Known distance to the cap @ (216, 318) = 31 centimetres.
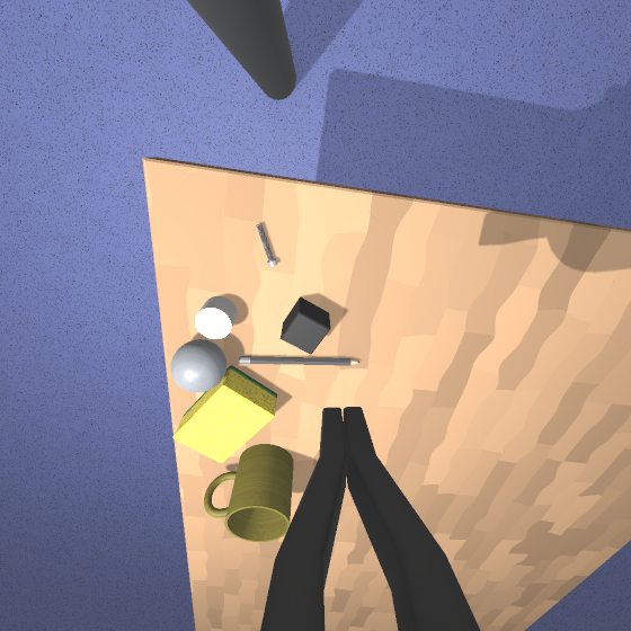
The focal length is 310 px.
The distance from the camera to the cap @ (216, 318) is 31 centimetres.
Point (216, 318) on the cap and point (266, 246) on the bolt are 8.8 centimetres apart.
